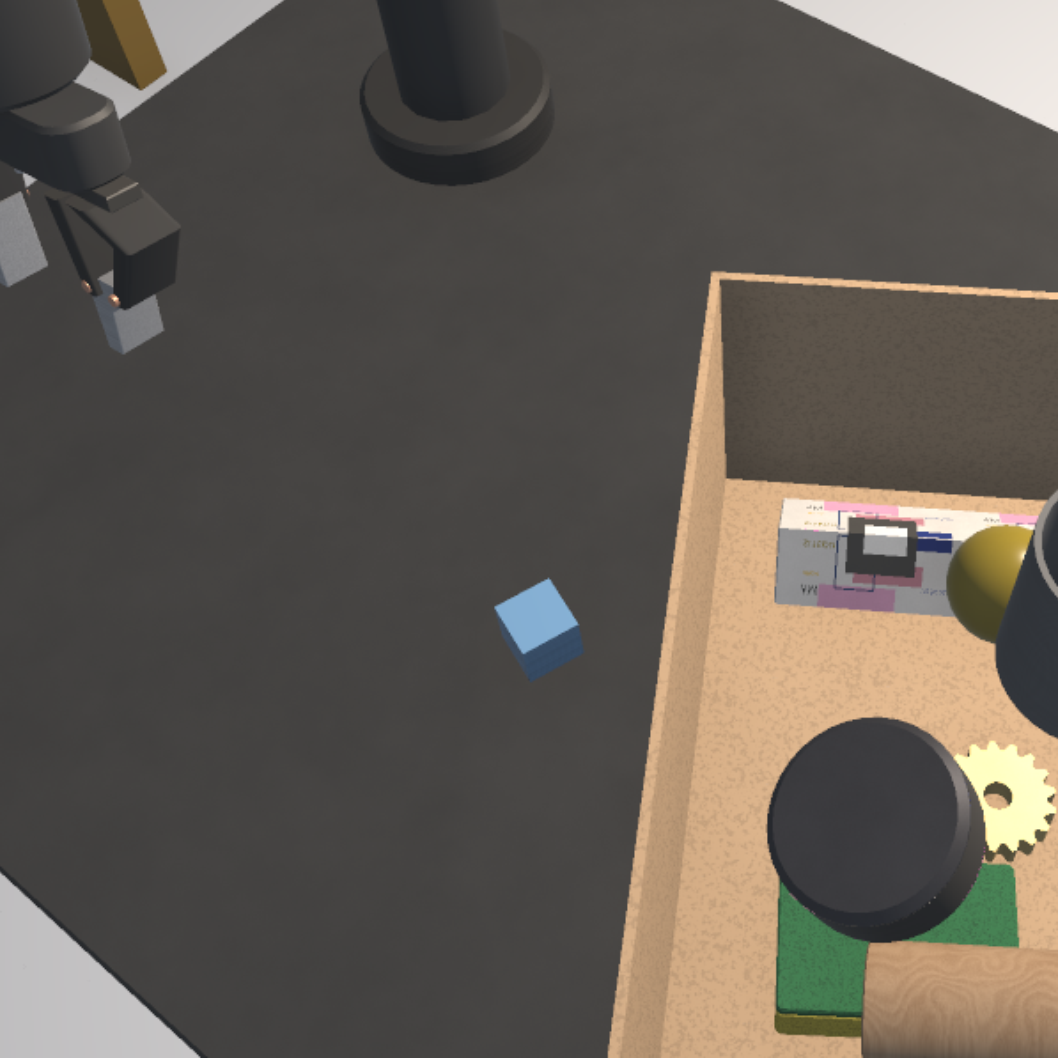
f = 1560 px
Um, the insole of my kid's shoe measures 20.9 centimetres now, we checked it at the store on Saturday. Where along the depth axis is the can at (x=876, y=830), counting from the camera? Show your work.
Physical span ≈ 8.7 cm
Opposite edges: (798, 751), (955, 908)
Span in pixels = sqrt((955 - 798)^2 + (908 - 751)^2) = 222 px
Depth = focal length * physical span / span in pixels = 1560 * 8.7 / 222 = 61.1 cm
